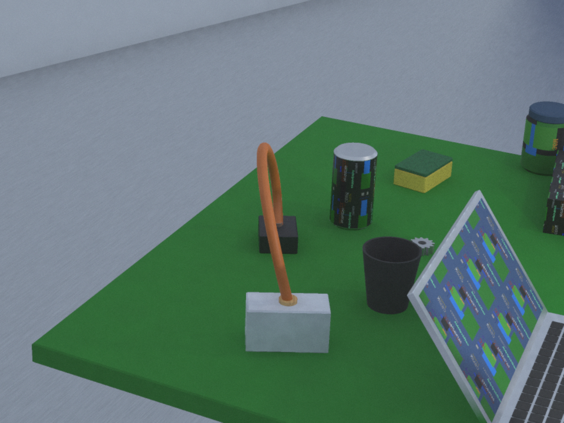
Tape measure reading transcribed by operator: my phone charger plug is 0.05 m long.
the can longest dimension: 0.13 m
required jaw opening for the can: 0.06 m
